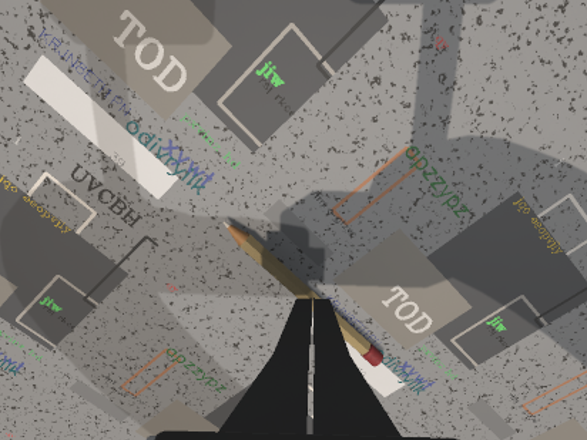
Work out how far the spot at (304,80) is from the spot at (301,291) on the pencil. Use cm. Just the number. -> 10.2
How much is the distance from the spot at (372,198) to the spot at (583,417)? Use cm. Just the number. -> 20.4
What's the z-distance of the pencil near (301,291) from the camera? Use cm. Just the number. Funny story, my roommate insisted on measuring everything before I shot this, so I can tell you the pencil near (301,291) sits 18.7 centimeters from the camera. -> 18.7
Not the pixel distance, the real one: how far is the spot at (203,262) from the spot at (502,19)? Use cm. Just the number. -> 17.9
